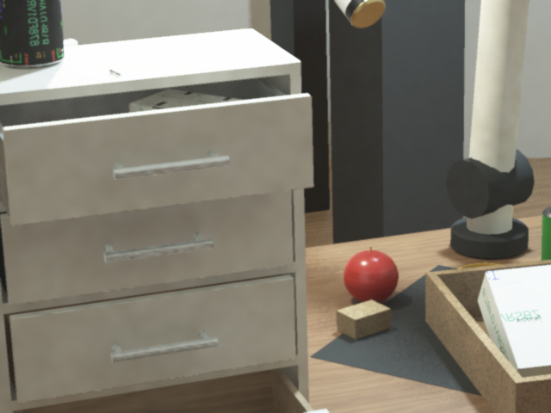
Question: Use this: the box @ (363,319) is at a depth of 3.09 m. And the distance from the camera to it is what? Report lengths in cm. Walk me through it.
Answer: Distance from the camera = 309.0 cm (given)
There's nothing to calculate: the depth is 309.0 cm.
